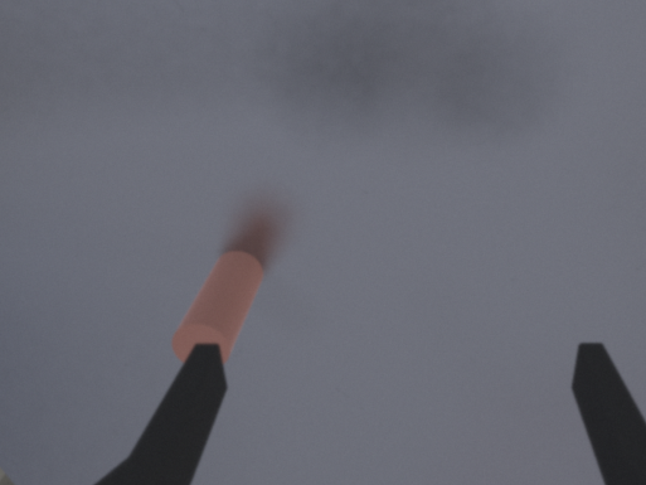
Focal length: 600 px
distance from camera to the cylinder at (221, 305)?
19.6 cm
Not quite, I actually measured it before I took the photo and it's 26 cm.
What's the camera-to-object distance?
26 cm
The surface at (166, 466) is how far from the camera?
13.5 cm
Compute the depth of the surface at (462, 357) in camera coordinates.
31.1 cm
